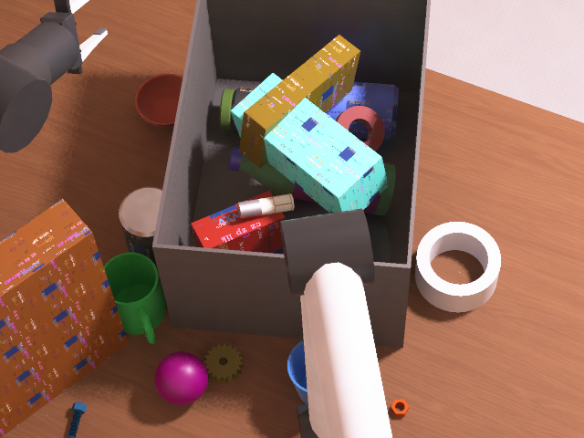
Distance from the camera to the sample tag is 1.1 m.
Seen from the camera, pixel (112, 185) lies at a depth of 1.9 m.
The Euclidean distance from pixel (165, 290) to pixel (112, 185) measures 0.3 m.
